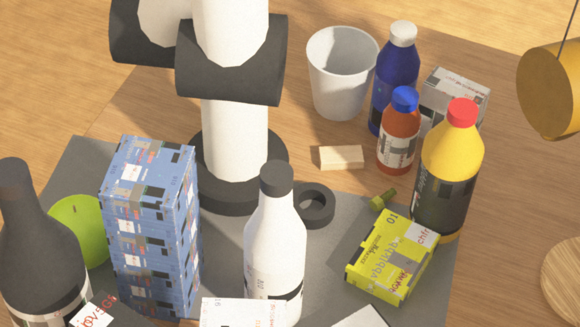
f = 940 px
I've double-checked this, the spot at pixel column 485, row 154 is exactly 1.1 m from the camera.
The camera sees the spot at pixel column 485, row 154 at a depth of 1.1 m.
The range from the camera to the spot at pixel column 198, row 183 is 1.019 m.
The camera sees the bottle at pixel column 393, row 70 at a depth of 1.024 m.
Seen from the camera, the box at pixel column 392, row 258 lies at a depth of 0.973 m.
